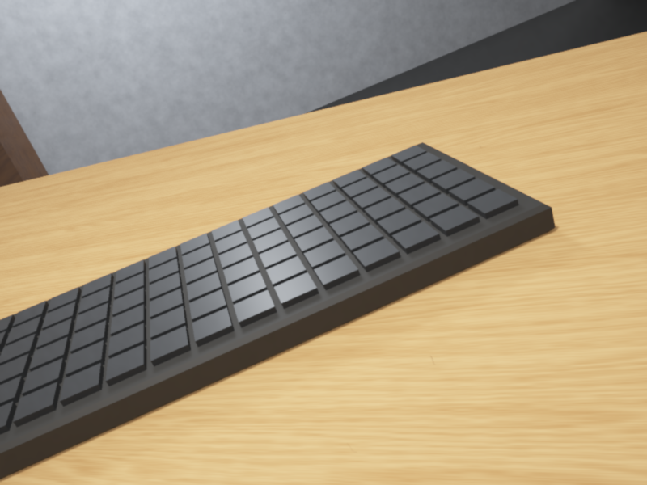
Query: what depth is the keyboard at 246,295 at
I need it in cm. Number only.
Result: 26.7
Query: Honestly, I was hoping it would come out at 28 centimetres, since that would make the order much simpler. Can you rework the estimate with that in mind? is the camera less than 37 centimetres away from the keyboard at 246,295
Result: yes
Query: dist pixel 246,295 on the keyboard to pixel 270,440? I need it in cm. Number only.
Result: 7.6
